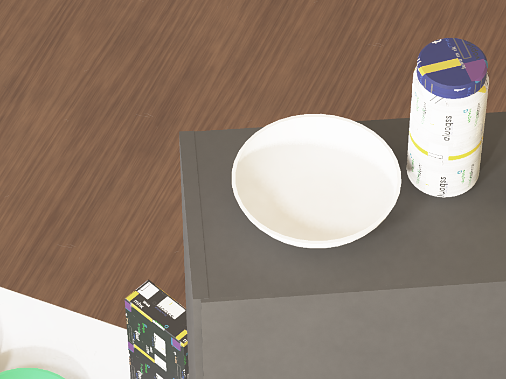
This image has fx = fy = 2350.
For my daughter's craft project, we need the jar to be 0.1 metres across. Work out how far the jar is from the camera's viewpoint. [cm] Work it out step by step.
Actual span: about 5.9 cm
Opposite edges: (411, 113), (484, 121)
Apparent span = sqrt((484 - 411)^2 + (121 - 113)^2) = 73 px
Depth = focal length * actual span / apparent span = 2350 * 5.9 / 73 = 189.9 cm
